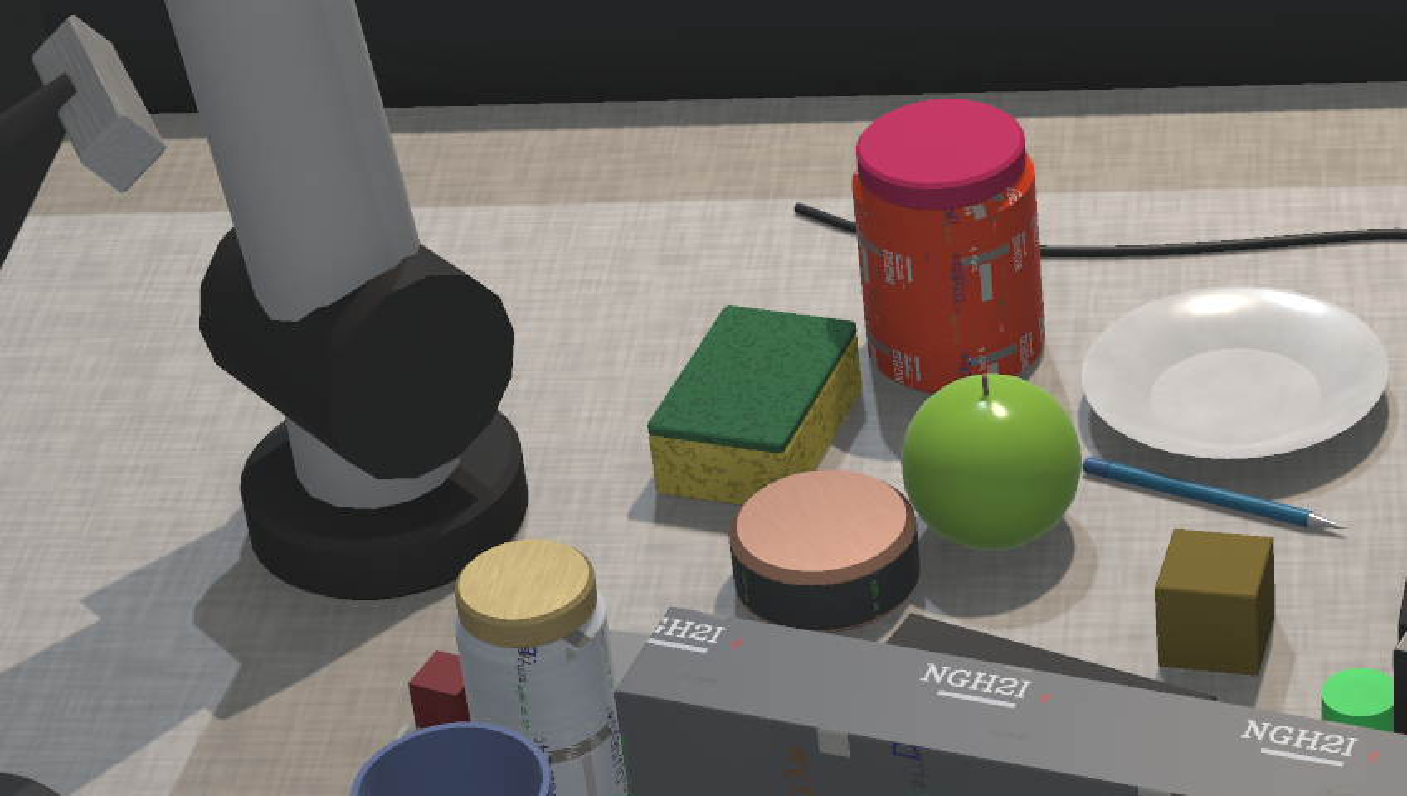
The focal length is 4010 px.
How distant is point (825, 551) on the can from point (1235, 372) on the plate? about 0.26 m
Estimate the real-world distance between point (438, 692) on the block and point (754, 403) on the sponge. about 0.23 m
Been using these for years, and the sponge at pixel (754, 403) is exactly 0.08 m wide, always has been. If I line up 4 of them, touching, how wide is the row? 0.32 m
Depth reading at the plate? about 1.97 m
